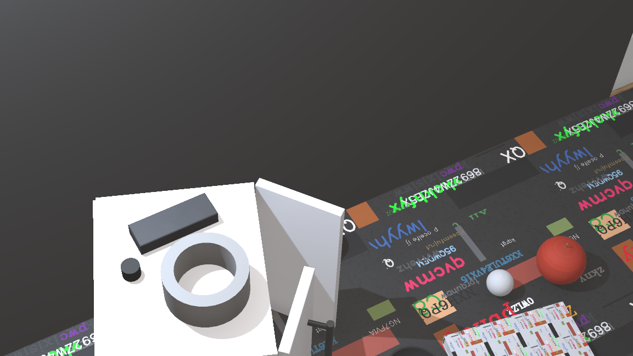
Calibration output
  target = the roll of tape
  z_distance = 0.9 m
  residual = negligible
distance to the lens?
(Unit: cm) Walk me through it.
Depth = 90.0 cm (given)
No estimate is needed, so the answer is 90.0 cm.
